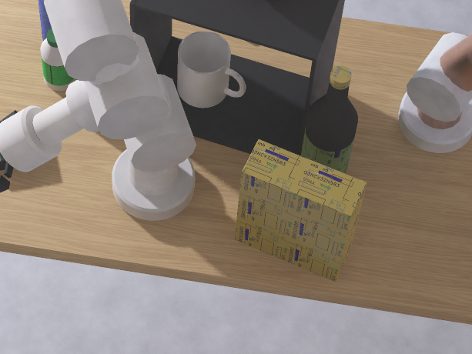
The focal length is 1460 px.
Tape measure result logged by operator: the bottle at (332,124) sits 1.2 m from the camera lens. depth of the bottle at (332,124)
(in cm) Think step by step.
Depth = 120.0 cm (from the question)
So the depth is 120.0 cm.
